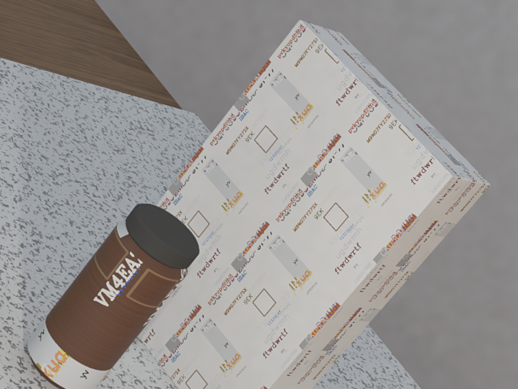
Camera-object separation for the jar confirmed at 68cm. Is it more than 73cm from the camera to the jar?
nope

